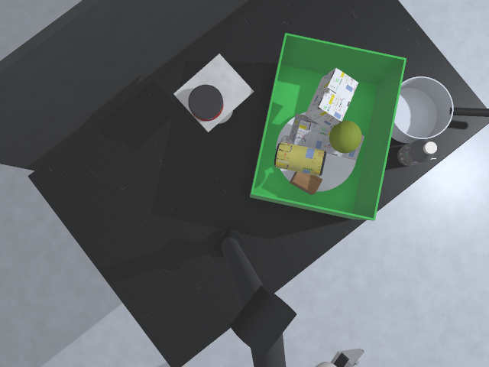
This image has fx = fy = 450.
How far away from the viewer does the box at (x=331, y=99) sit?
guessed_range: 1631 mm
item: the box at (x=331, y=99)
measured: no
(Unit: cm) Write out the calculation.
Physical span ≈ 9.0 cm
Opposite edges: (315, 91), (347, 105)
Apparent span = √((347 − 315)² + (105 − 91)²) = 35 px
Depth = focal length × physical span ÷ apparent span = 450 × 9.0 ÷ 35 = 115.7 cm
